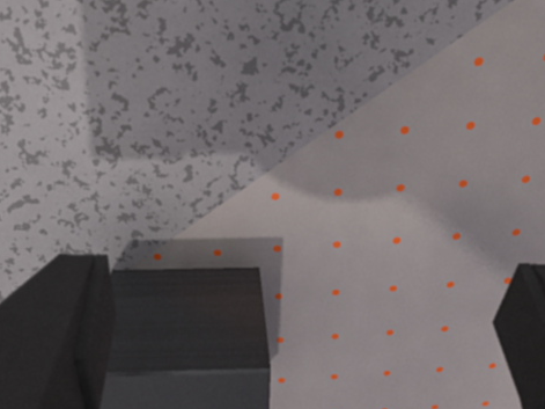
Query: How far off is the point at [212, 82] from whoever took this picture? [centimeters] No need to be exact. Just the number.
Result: 17
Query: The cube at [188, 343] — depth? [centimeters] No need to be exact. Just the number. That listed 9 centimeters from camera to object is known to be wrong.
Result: 17
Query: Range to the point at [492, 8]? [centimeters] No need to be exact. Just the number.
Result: 17
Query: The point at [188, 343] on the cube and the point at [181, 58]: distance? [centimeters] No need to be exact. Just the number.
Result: 7
